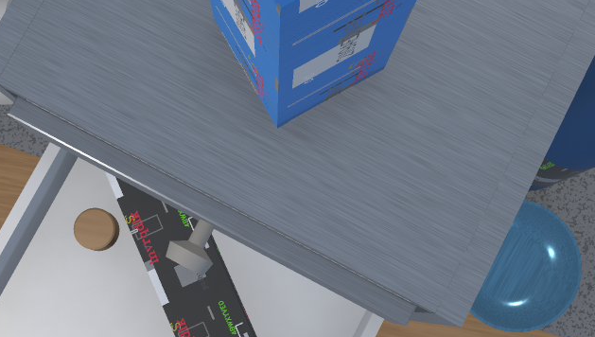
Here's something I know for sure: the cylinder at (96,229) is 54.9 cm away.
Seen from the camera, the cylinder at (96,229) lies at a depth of 54.9 cm.
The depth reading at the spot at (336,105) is 43.7 cm.
